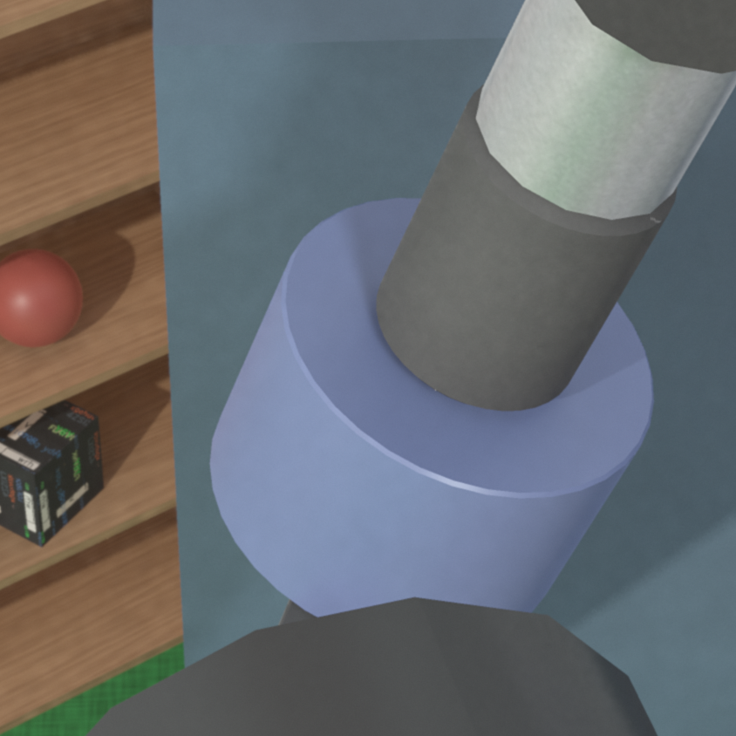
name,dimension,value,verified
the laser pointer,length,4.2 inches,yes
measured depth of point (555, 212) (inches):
17.6
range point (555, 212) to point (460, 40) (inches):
4.6
